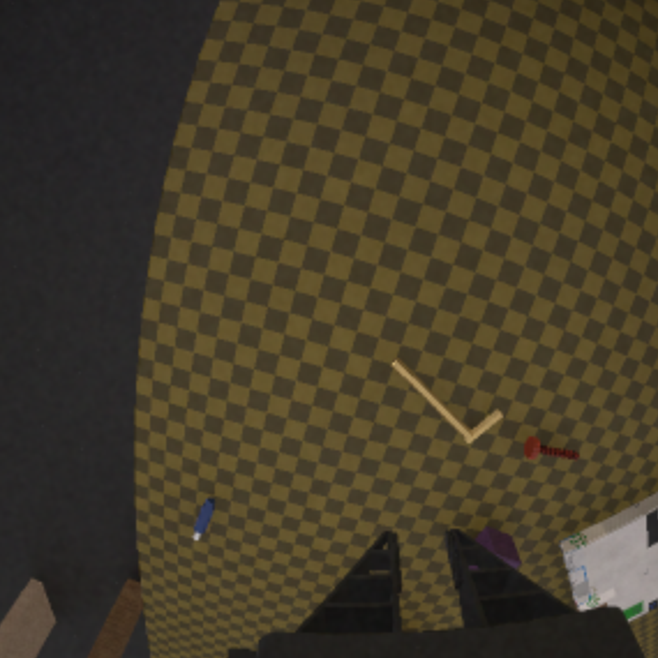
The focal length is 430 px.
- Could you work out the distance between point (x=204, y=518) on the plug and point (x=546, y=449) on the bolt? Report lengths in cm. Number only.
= 23.8
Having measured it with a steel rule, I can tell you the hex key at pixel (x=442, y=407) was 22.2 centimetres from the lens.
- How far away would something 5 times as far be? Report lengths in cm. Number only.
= 111
